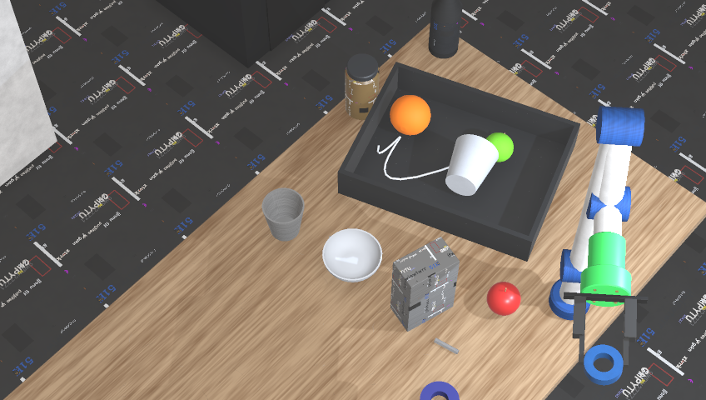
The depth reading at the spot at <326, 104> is 3.8 m.
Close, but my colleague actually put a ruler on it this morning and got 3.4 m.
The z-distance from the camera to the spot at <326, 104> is 3.4 m.
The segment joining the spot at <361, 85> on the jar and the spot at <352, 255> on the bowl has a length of 0.3 m.
